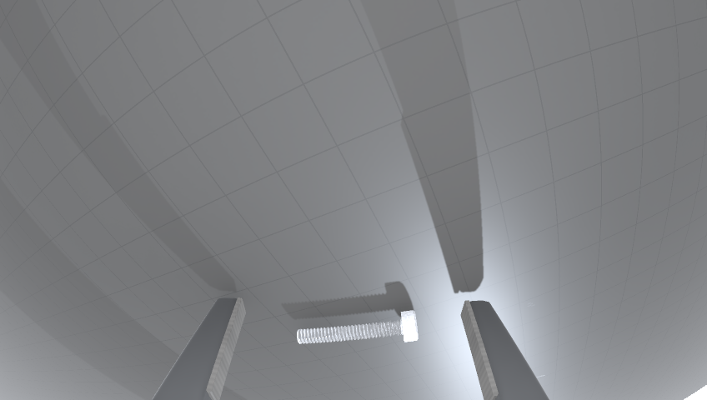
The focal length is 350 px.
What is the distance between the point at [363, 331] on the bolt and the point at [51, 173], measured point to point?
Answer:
105 millimetres
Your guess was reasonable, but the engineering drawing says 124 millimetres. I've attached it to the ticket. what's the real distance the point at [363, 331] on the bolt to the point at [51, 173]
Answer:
124 millimetres
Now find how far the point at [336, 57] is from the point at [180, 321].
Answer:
122 millimetres
